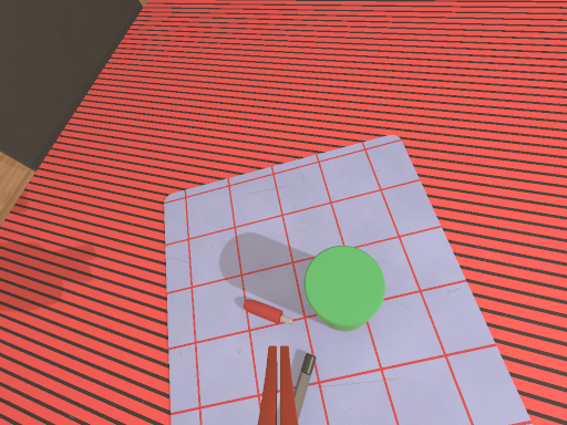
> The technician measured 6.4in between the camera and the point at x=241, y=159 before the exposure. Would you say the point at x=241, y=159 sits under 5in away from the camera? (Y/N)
N
